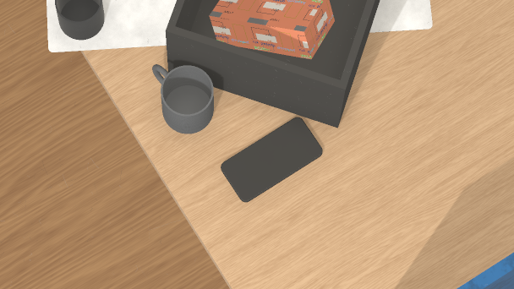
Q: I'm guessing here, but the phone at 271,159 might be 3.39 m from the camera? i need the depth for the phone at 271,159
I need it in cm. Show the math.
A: Real size ~ 7.7 cm
Edges: (259, 139), (284, 178)
Size in pixels = sqrt((284 - 259)**2 + (178 - 139)**2) = 46 px
Focal length ~ 2100 px
Distance = focal length * real size / size in pixels = 2100 * 7.7 / 46 = 351.5 cm
